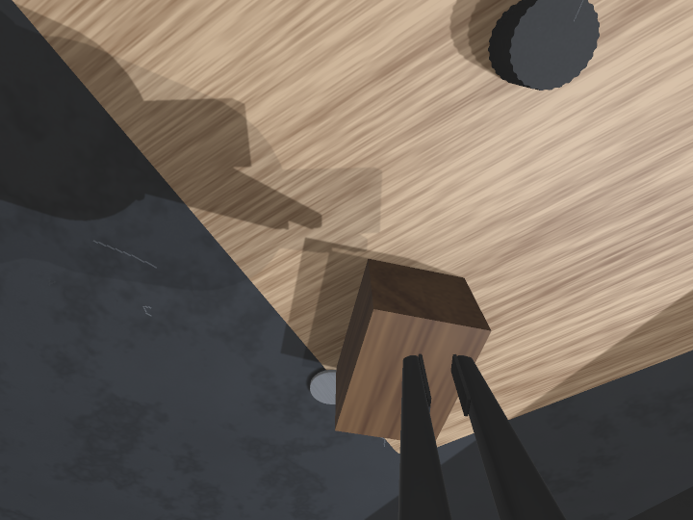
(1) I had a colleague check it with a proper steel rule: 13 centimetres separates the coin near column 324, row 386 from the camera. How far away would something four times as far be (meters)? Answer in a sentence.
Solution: It works out to 0.52 meters.
